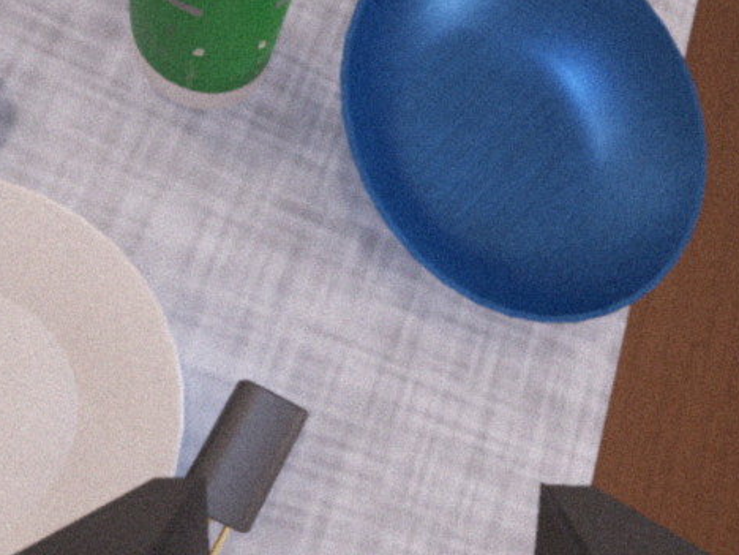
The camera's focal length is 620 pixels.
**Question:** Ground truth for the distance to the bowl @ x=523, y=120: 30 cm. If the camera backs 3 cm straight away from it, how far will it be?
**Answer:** 33 cm

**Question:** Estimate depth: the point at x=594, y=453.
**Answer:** 28.8 cm

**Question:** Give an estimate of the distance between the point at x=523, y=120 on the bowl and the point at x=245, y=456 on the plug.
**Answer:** 20 cm

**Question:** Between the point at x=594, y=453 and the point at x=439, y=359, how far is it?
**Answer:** 8.8 cm

